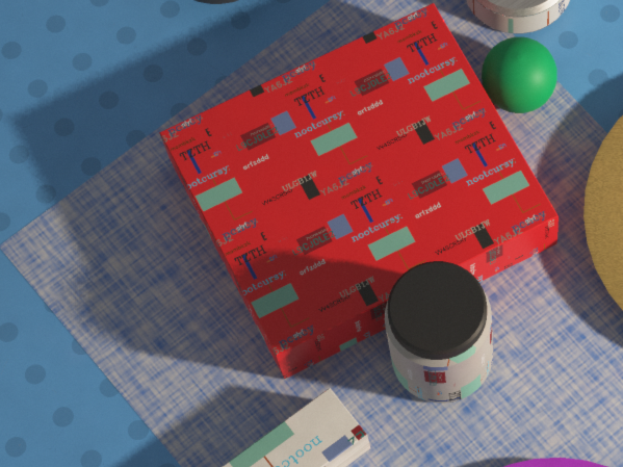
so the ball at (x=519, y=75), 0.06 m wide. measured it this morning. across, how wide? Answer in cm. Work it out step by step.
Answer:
Actual size = 6.0 cm (given)
No estimate is needed, so the answer is 6.0 cm.
